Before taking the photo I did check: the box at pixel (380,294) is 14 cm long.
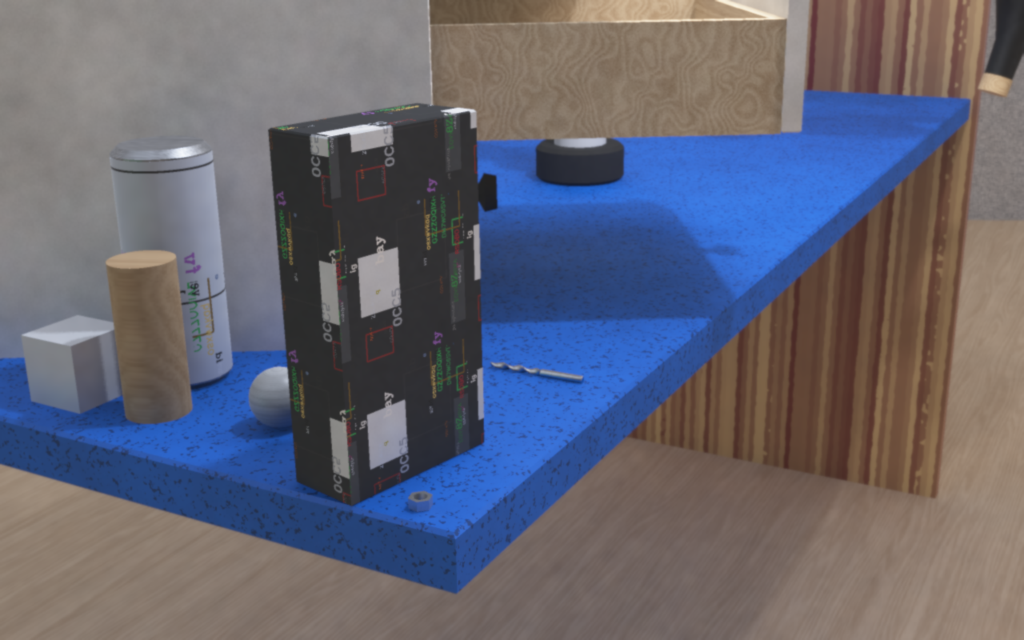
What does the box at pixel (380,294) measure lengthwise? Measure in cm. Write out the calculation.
Real size = 14.0 cm, as given
There's nothing to calculate: the length is 14.0 cm.
